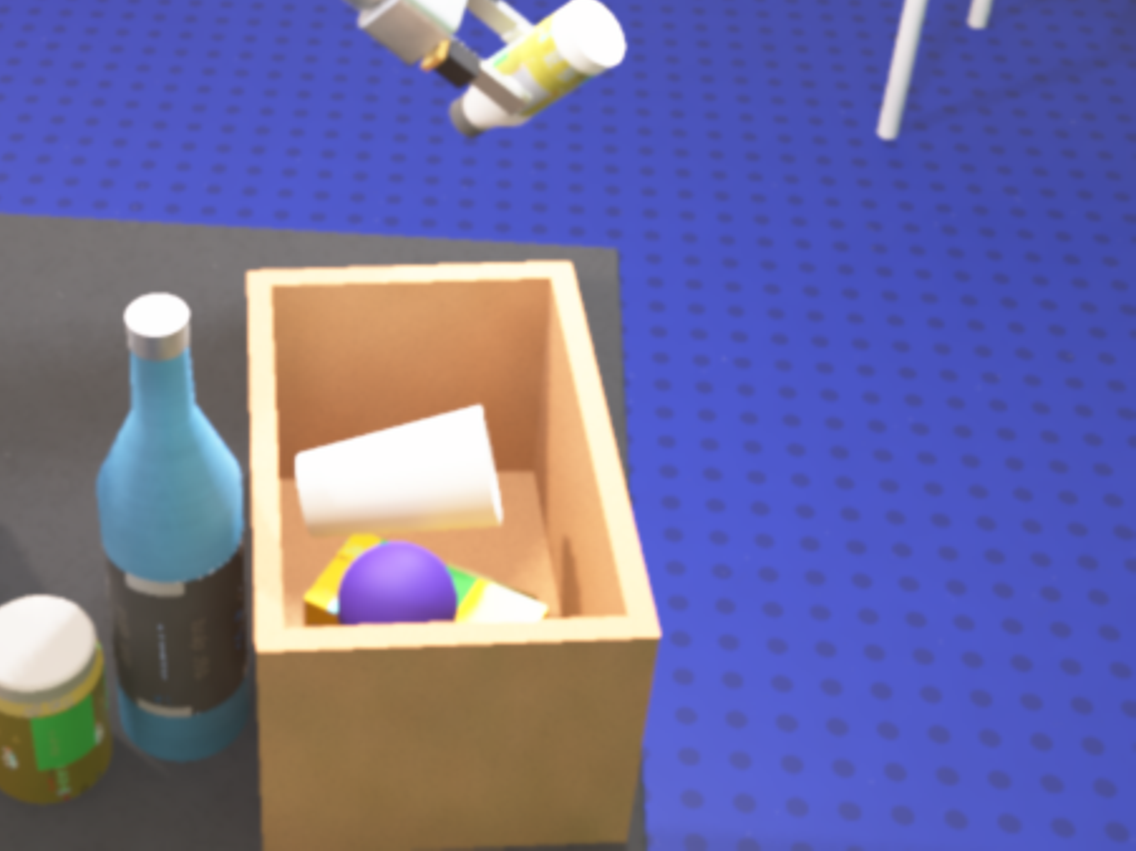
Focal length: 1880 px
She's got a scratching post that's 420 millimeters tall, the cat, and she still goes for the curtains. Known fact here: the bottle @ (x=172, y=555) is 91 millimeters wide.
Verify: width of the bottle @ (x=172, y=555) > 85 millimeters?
Yes
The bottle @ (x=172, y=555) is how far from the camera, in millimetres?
1228 millimeters
